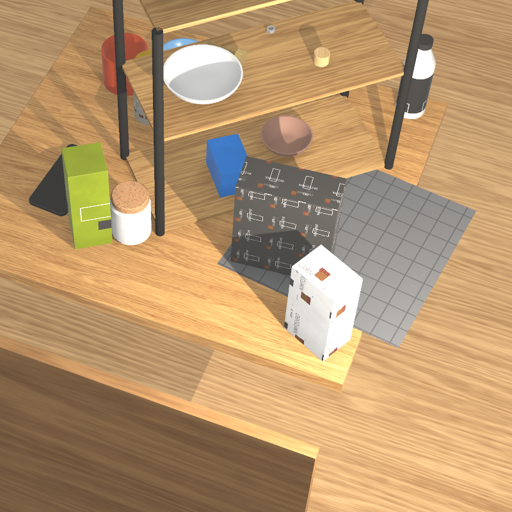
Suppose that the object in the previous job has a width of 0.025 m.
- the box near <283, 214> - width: 0.17 m.
